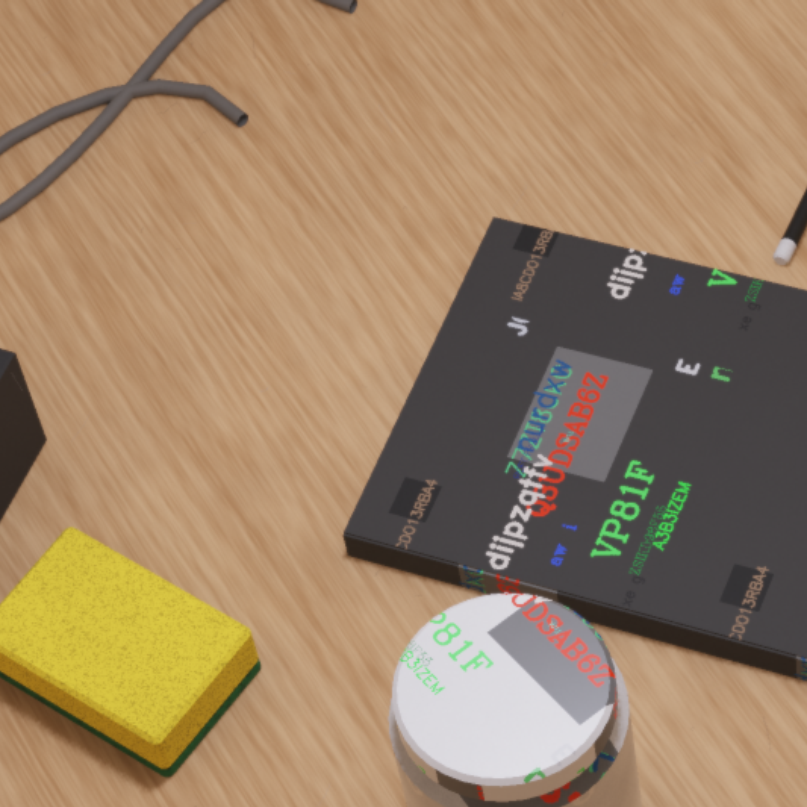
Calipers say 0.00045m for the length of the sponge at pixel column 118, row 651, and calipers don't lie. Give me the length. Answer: I think there's been a mix-up: it looks like 0.1m, not 0.00045m.
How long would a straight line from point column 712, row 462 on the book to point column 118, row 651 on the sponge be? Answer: about 0.25m
